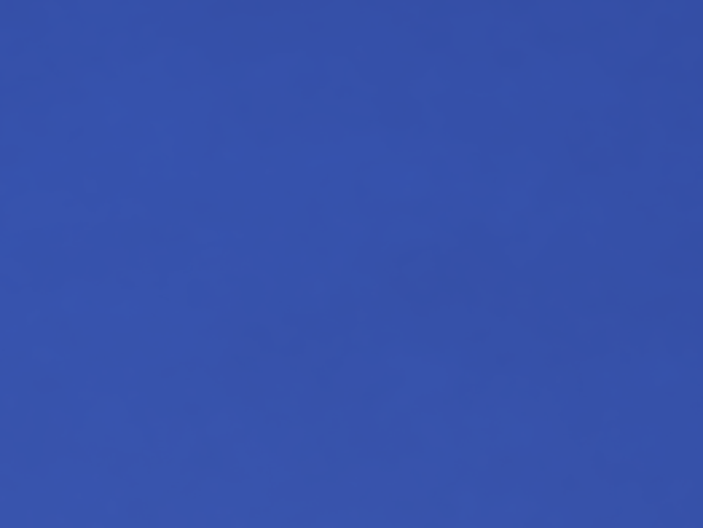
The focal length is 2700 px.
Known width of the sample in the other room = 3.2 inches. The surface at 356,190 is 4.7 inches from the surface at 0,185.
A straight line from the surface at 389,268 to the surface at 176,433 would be 4.1 inches long.
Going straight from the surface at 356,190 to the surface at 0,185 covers 4.7 inches.
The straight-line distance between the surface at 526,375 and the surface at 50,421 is 5.4 inches.
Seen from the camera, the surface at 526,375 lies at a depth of 30.5 inches.
